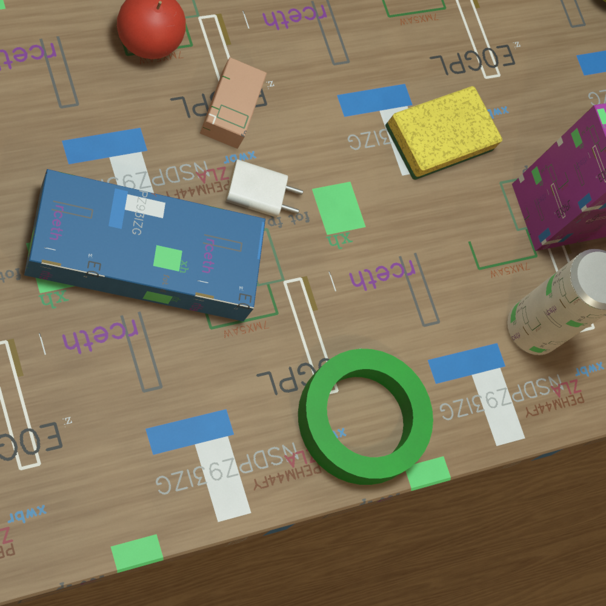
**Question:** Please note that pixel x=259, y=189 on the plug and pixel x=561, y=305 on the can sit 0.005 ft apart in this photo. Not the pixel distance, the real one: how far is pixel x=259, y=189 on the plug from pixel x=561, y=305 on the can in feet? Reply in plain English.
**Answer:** Roughly 0.9 ft. The 0.005 ft figure must have the wrong number or unit.

